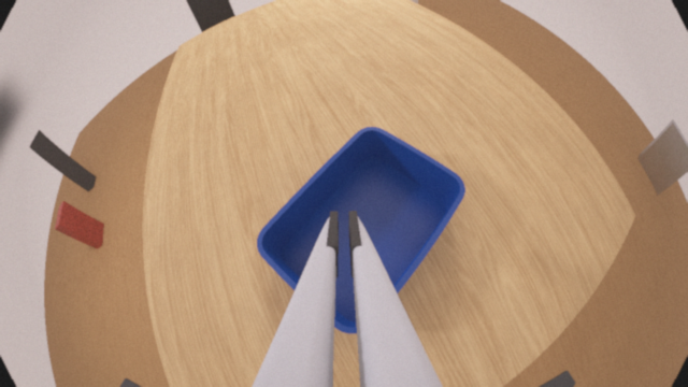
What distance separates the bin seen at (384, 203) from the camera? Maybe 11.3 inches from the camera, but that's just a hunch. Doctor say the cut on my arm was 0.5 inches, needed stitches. 10.2 inches
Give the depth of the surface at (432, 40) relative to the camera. 16.3 inches
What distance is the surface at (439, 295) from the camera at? 8.3 inches
